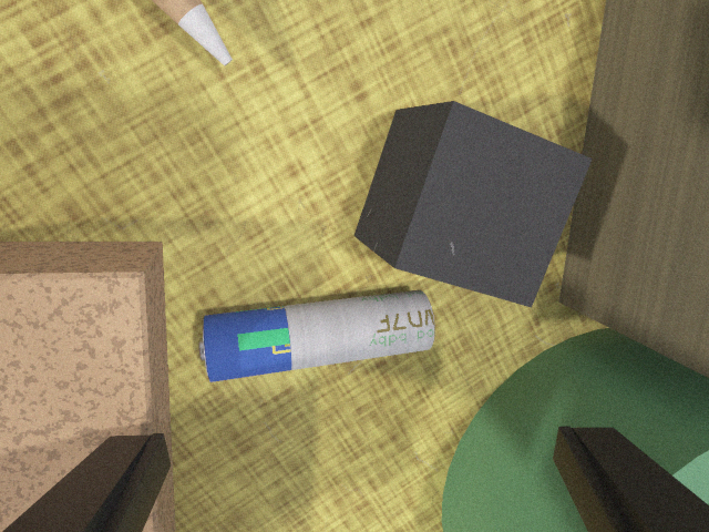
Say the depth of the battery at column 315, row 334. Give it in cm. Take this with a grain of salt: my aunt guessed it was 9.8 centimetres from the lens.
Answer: 10.5
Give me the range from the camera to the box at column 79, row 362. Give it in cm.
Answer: 8.2
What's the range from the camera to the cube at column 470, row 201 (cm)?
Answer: 8.8
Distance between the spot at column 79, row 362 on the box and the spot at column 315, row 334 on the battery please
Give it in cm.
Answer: 4.4
